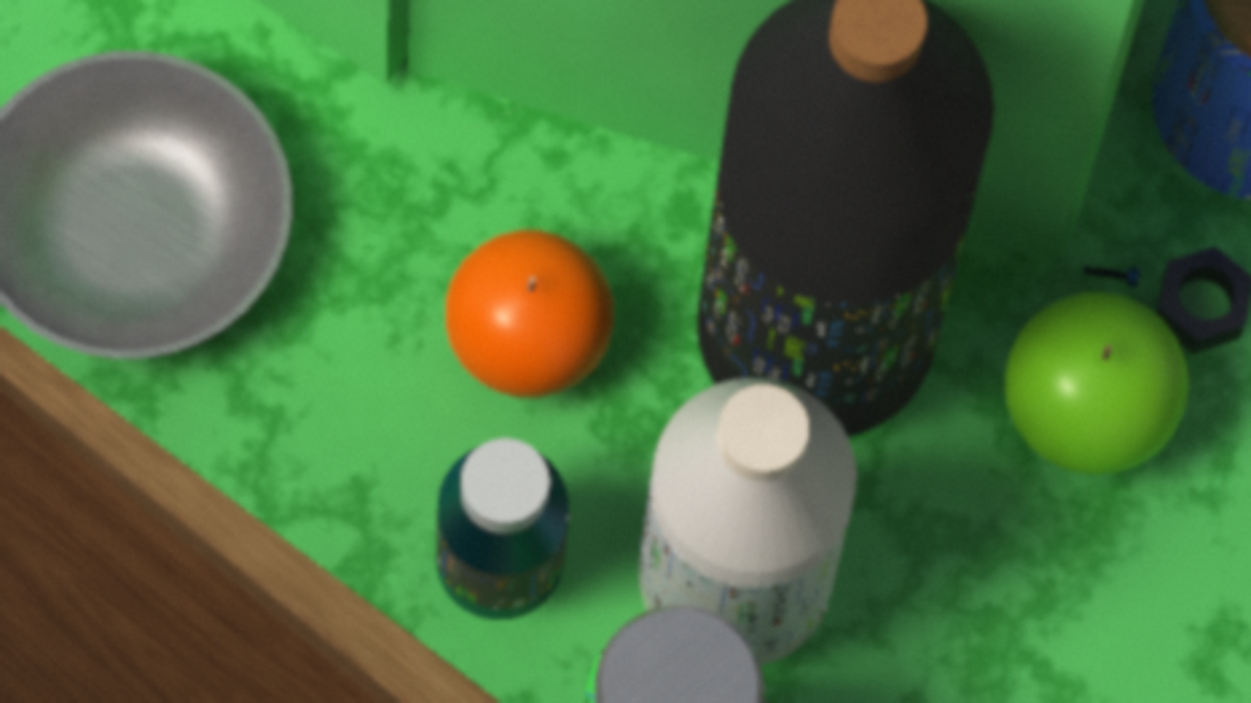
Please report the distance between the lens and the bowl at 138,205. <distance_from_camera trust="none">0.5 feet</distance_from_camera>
The depth at the bowl at 138,205 is 7.9 feet.
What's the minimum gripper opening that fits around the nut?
The span of the nut from edge to edge is 0.1 feet.
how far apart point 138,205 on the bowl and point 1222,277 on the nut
The 3D distance between point 138,205 on the bowl and point 1222,277 on the nut comes to 1.3 feet.
